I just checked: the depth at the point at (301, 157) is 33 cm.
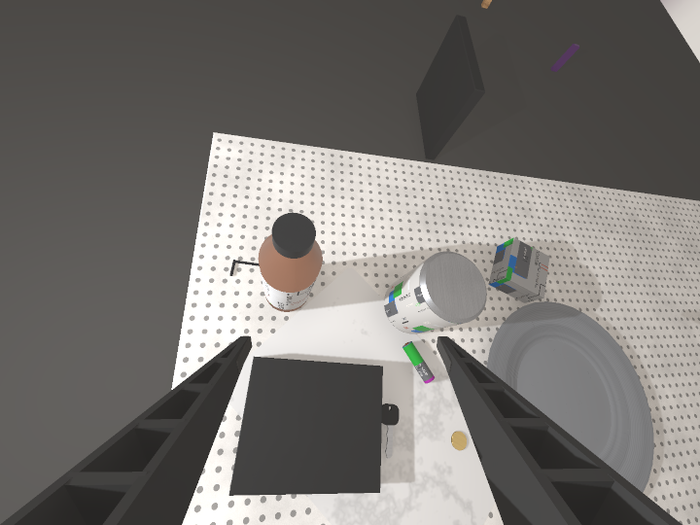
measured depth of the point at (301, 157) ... 33 cm
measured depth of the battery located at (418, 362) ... 26.9 cm
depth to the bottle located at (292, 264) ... 16.7 cm
